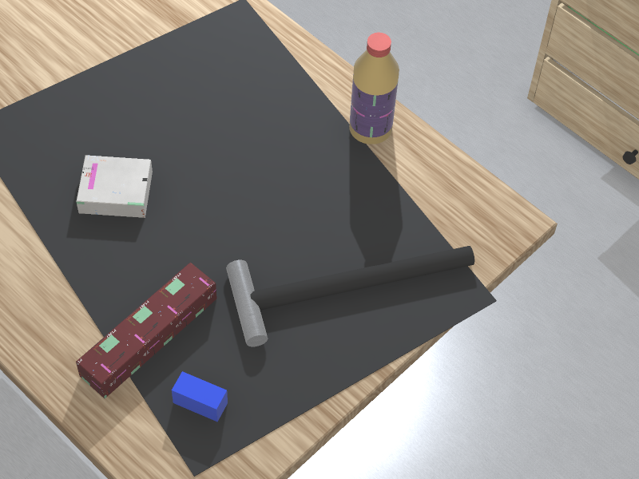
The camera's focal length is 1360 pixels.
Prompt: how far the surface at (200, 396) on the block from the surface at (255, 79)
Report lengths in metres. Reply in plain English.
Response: Roughly 0.51 m.

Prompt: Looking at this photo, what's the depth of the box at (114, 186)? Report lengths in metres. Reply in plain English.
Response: 1.75 m.

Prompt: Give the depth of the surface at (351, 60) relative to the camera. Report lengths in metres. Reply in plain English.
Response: Estimated at 2.91 m.

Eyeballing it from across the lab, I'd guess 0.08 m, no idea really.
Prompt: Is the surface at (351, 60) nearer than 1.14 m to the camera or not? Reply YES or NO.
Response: NO

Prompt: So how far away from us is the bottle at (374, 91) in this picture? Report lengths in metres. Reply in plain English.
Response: 1.74 m.

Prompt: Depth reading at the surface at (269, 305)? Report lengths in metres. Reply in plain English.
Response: 1.67 m or so.

